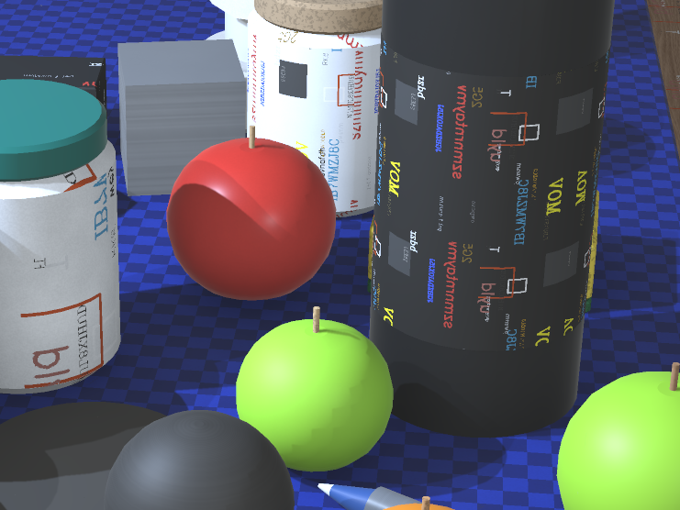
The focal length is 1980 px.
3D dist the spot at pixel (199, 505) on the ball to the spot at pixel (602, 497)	14.1 cm
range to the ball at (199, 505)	65.7 cm
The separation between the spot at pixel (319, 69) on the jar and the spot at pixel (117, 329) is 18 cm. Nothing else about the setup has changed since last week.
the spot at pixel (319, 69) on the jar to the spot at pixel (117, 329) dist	18 cm
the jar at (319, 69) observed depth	95.1 cm
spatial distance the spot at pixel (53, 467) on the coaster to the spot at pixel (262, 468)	12.7 cm
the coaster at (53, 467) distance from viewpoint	77.4 cm
